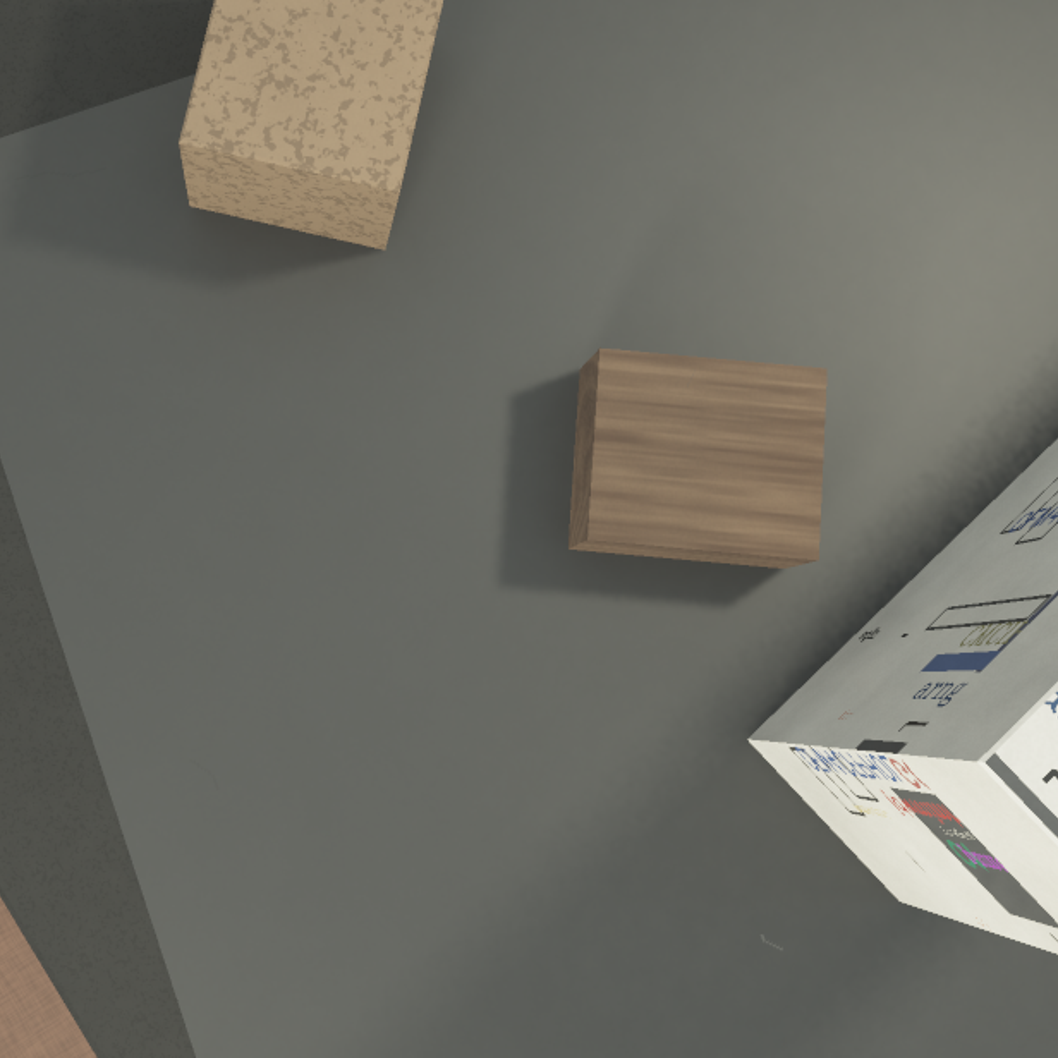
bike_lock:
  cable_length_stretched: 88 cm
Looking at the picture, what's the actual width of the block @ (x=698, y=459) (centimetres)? 6.6 centimeters.
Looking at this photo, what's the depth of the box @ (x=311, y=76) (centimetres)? 44.9 centimeters.
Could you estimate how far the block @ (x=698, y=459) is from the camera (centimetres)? 46.6 centimeters.
